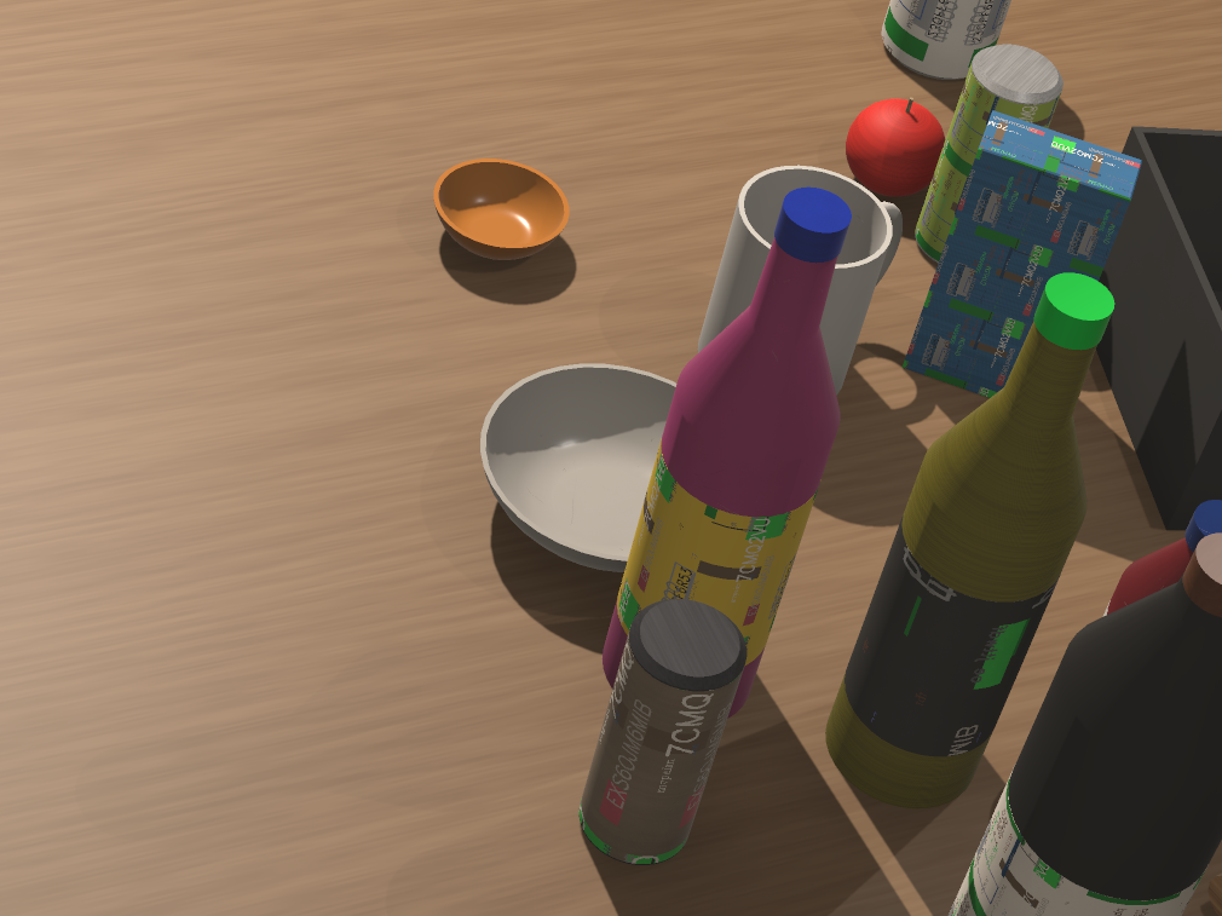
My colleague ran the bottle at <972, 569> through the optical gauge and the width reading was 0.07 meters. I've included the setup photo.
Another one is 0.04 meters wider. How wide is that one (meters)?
Going by the figure you gave, it's 0.11 meters.
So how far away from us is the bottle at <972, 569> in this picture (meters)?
It's 1.21 meters away.
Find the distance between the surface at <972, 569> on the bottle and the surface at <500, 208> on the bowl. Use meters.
It comes to 0.45 meters.
